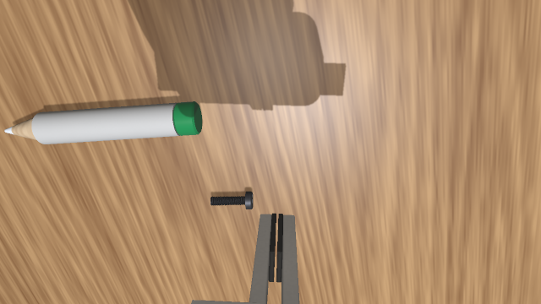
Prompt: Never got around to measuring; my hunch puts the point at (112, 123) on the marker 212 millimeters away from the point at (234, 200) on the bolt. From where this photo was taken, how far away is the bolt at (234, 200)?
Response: 202 millimeters.

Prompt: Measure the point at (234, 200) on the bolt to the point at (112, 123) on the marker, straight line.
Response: 83 millimeters.

